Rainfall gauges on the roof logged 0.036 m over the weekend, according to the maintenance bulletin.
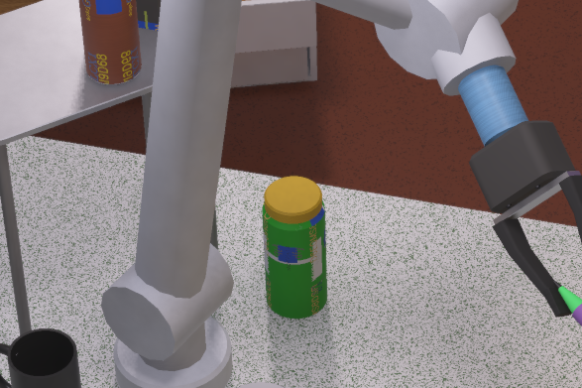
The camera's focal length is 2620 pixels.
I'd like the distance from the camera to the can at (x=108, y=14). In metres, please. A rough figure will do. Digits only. 2.4
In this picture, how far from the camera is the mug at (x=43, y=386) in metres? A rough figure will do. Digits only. 2.5
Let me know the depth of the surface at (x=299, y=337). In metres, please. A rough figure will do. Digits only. 2.7
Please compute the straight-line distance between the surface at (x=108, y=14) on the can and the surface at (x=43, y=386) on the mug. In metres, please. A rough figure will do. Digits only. 0.4
